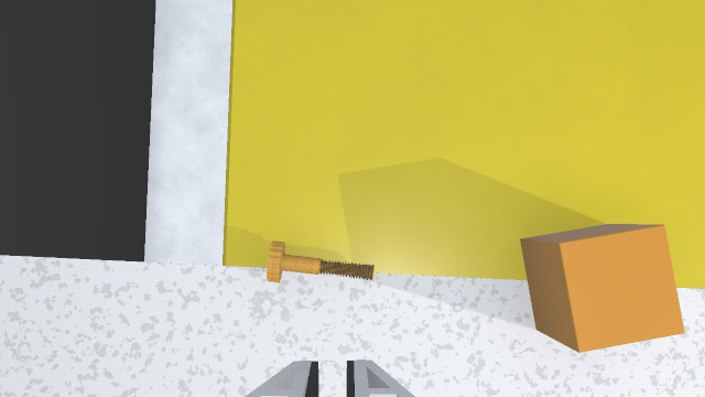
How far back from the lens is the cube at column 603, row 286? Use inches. About 8.5 inches from the camera.
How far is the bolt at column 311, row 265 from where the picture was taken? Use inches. 9.6 inches, roughly.
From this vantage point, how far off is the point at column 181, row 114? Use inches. I'd estimate 41.5 inches.
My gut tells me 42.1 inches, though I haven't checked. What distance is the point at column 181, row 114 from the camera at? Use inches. The depth is 41.5 inches.
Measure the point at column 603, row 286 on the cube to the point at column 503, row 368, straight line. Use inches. Roughly 2.8 inches.
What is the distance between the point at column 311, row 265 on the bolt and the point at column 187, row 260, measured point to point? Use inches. Roughly 33.9 inches.
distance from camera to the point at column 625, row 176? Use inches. The camera is 10.5 inches from the point at column 625, row 176.
